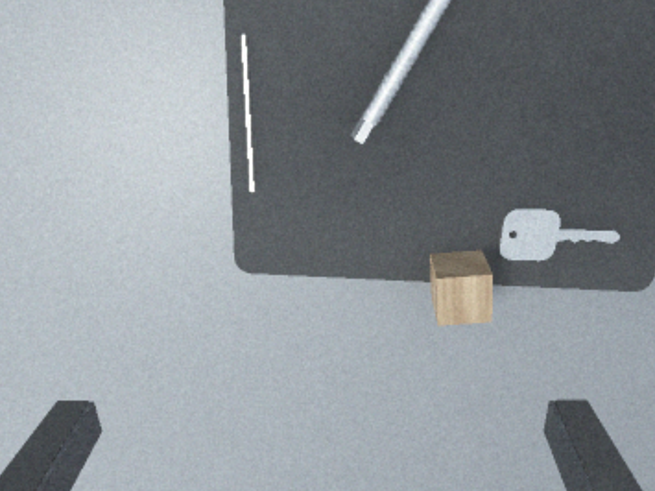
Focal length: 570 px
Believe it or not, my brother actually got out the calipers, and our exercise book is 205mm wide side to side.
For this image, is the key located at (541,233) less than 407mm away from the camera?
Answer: yes
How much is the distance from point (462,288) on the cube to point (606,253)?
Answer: Looks like 79mm.
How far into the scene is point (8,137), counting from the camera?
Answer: I'd estimate 267mm.
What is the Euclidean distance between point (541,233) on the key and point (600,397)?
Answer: About 115mm apart.
